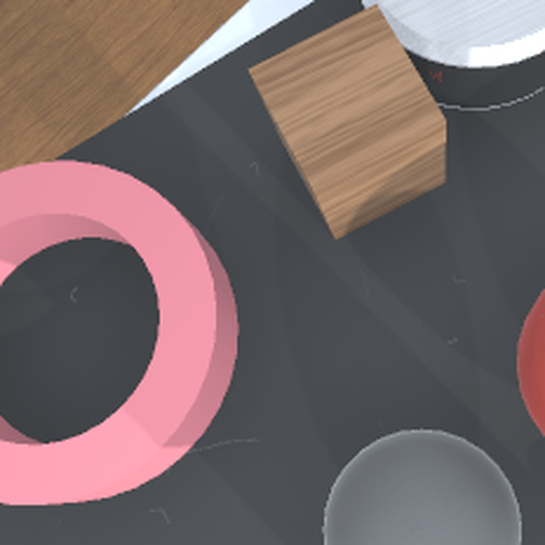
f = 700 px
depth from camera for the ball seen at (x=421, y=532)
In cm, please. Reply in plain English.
Estimated at 16.3 centimeters.

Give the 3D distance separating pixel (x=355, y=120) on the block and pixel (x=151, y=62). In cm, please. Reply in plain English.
It's about 114.8 centimeters.

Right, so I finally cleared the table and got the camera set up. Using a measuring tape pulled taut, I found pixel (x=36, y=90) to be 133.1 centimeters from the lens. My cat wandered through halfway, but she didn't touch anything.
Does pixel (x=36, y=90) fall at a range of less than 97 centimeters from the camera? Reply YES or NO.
NO.

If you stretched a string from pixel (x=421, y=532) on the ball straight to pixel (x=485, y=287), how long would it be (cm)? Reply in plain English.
Straight line: 9.9 centimeters.

